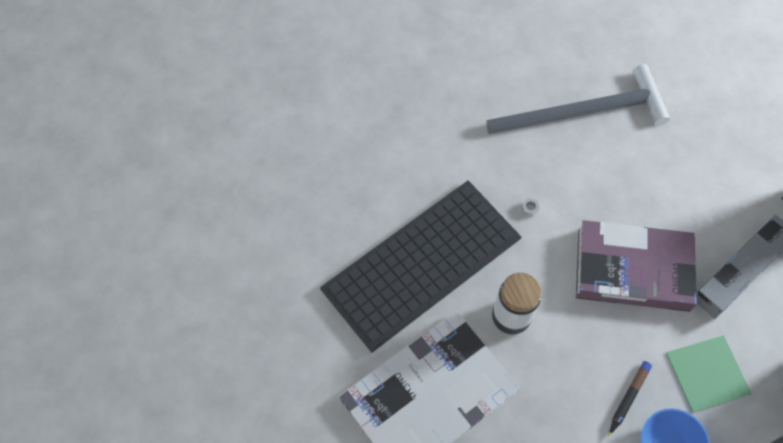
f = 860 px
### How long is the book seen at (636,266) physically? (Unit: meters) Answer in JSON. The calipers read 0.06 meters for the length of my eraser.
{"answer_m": 0.18}

